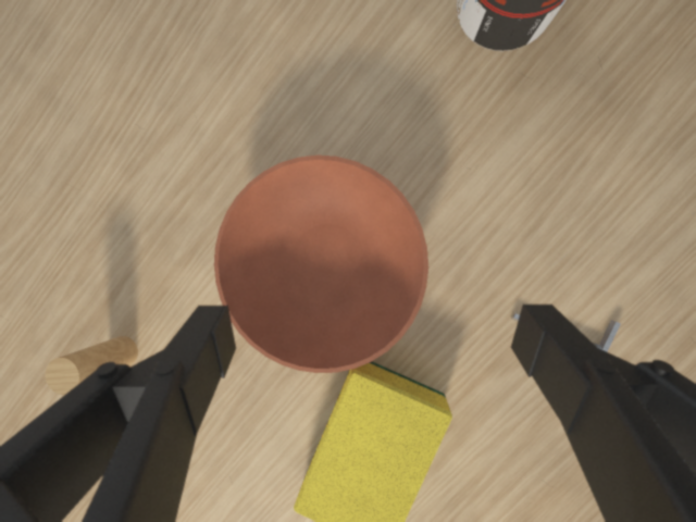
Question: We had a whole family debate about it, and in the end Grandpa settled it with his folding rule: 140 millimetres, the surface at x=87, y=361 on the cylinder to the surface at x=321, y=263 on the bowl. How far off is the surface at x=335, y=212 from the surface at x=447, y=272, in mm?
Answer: 74

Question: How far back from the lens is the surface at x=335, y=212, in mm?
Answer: 206

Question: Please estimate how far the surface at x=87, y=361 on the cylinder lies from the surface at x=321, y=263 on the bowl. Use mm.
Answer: 140

